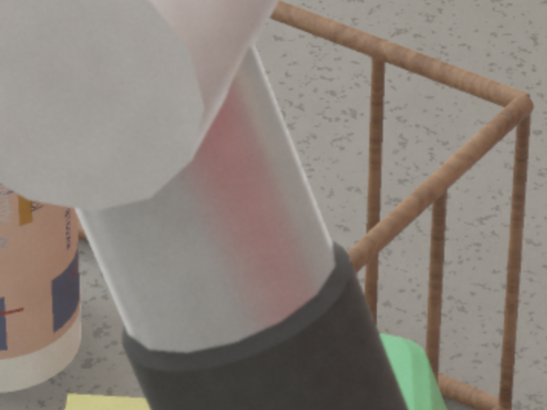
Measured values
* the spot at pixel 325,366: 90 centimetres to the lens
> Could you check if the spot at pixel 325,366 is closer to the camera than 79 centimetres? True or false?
False.
